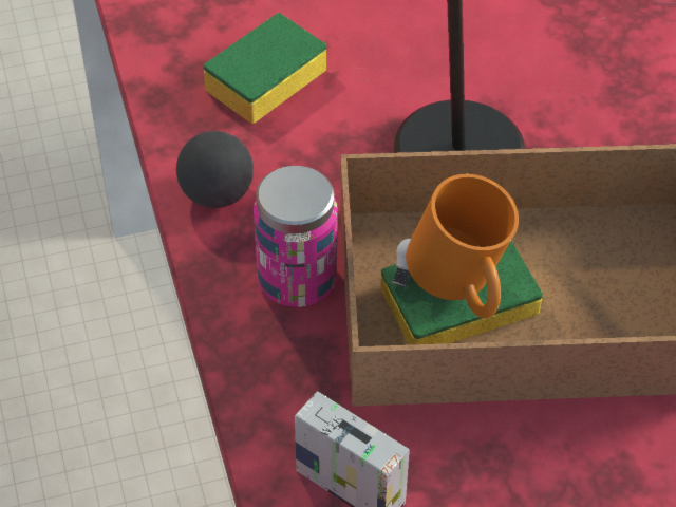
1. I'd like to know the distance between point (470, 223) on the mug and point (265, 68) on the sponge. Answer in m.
approx. 0.278 meters
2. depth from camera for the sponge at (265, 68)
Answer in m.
approx. 1.431 meters
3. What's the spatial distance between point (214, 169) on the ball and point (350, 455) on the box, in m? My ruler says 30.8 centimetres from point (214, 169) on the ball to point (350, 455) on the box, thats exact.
0.308 meters
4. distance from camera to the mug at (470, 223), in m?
approx. 1.267 meters
